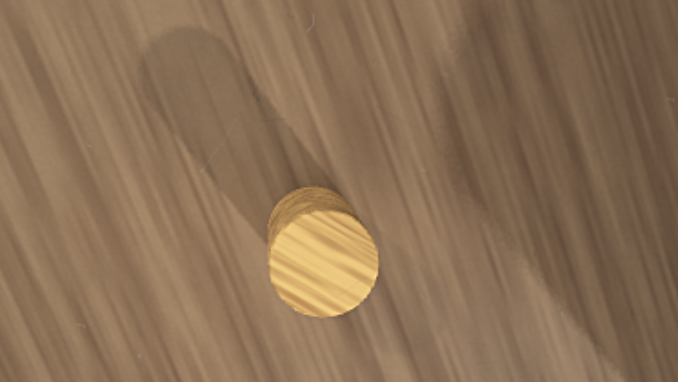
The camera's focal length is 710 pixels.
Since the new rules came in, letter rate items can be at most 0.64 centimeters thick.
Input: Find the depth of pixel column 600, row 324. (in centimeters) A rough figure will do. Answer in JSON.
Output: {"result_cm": 22}
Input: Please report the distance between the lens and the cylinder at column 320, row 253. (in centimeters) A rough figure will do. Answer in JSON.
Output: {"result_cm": 16}
